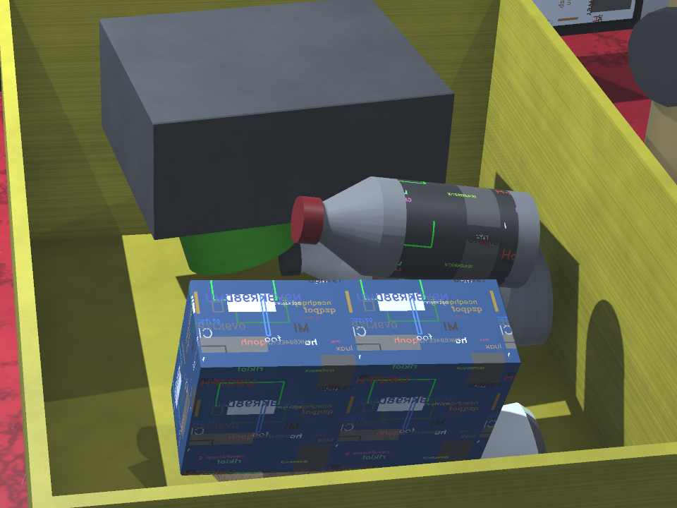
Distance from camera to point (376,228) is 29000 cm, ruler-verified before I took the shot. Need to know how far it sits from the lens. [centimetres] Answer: That 29000 cm doesn't fit this picture. I'd estimate 100.3 cm.
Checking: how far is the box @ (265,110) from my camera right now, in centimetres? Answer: about 103.9 cm
